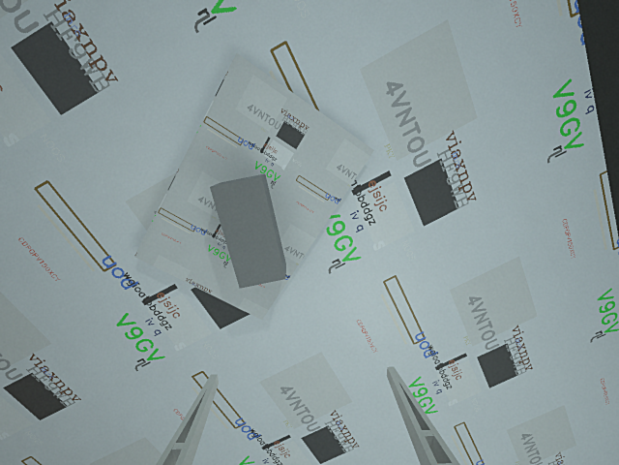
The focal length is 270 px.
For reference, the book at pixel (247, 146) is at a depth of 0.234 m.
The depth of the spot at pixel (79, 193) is 0.246 m.
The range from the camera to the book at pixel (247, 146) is 0.234 m.
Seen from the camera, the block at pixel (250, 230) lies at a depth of 0.222 m.
